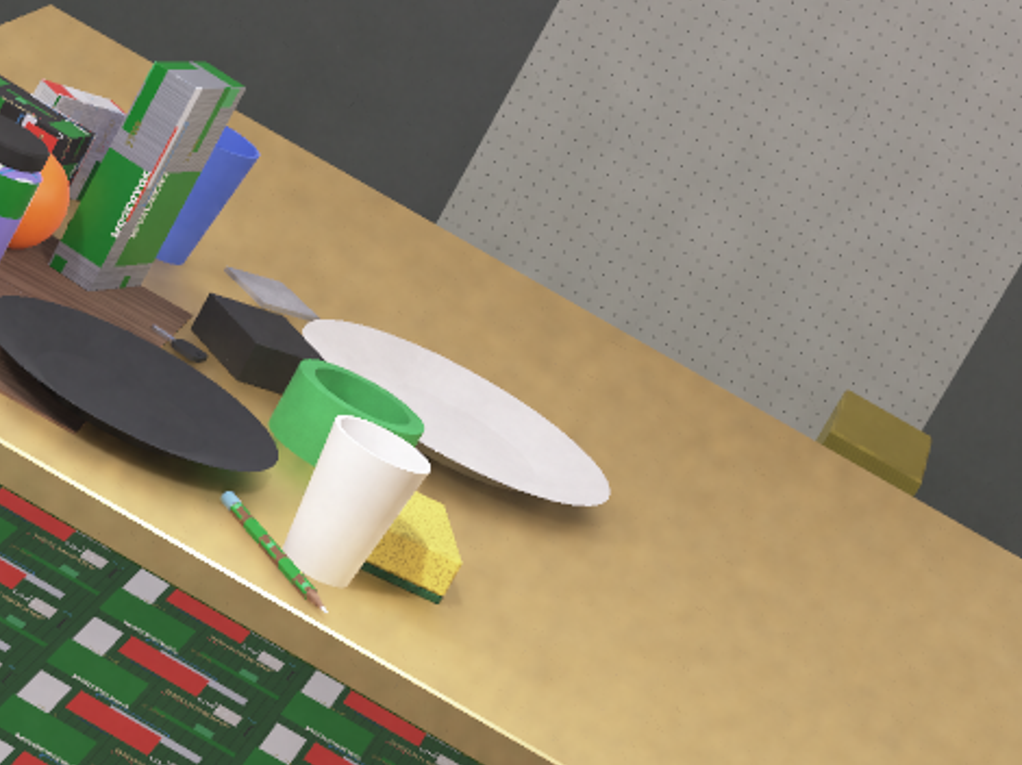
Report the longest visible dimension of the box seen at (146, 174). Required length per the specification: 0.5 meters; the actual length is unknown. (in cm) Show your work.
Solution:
Depth: about 307.5 cm
Endpoints: (86, 290), (206, 63)
Size in pixels = sqrt((206 - 86)^2 + (290 - 63)^2) = 257 px
Focal length: about 4270 px
Real size = depth * size in pixels / focal length = 307.5 * 257 / 4270 = 18.5 cm
